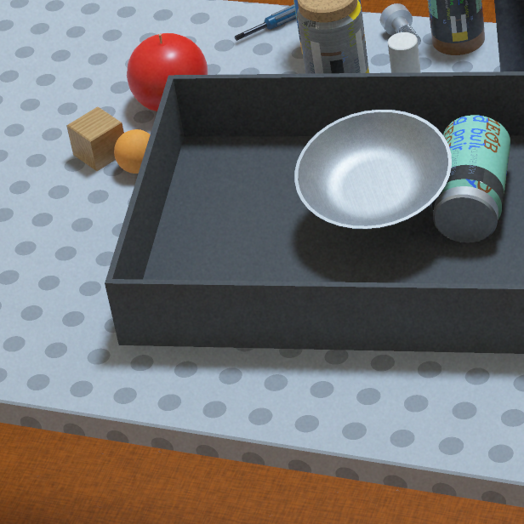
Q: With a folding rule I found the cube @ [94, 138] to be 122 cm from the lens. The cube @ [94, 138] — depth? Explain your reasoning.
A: Depth = 122.0 cm (from the question)
Answer: 122.0 cm
